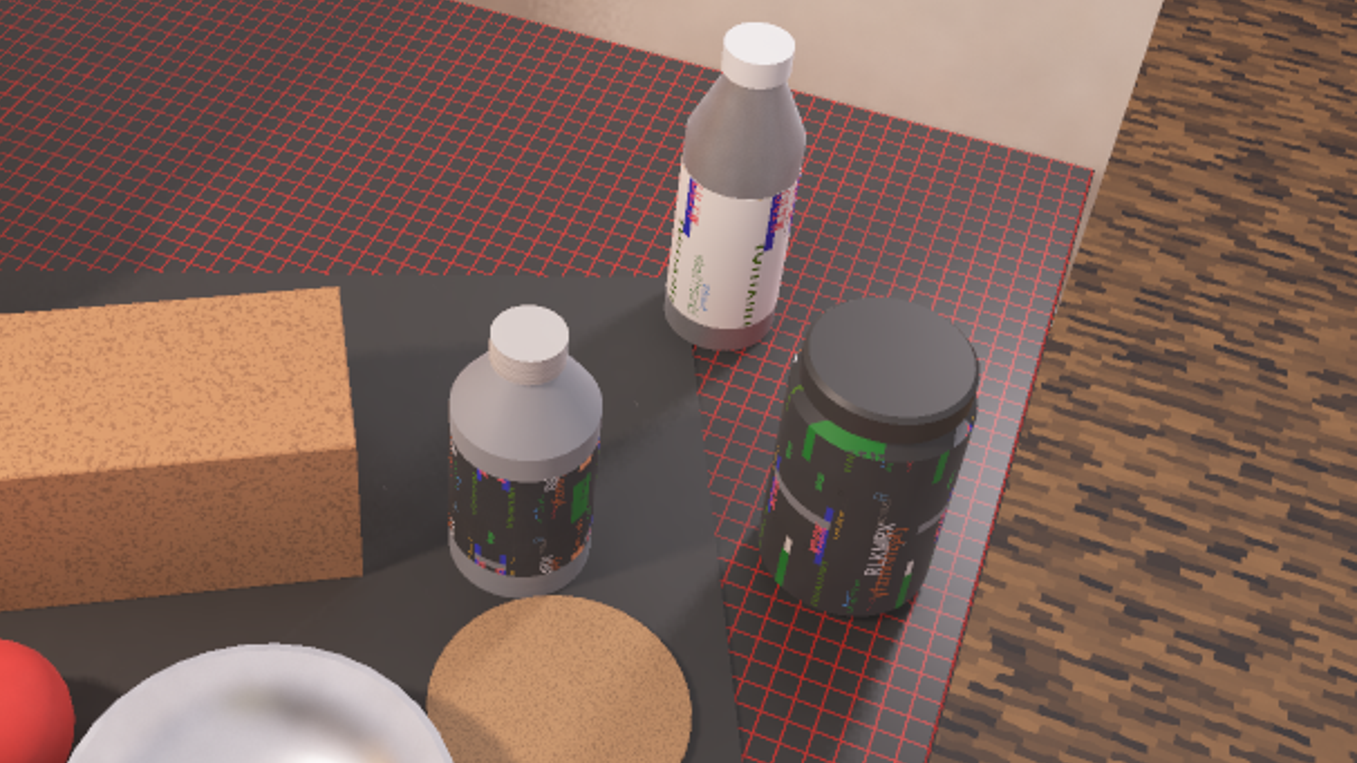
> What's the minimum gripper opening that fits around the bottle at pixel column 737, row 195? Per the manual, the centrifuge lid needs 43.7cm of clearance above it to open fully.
5.1cm
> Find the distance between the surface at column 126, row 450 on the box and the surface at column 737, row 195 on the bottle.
28.6cm
